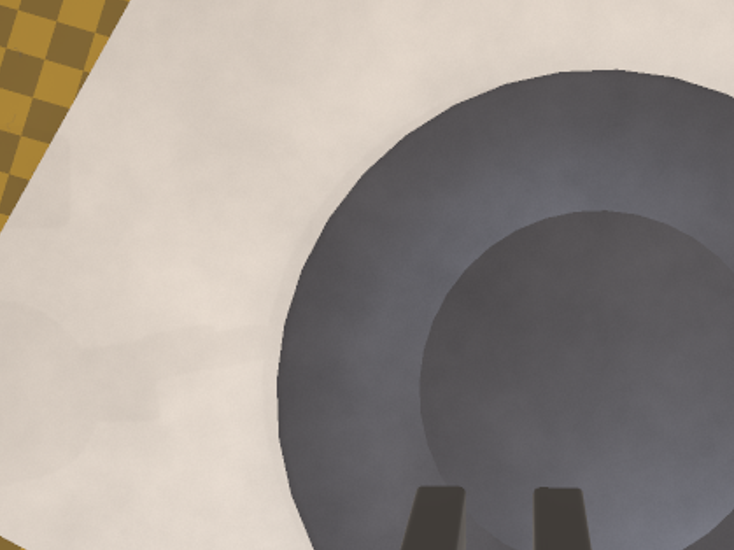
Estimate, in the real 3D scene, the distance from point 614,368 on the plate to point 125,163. Looks like 228 mm.
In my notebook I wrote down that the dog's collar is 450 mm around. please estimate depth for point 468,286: 329 mm or so.
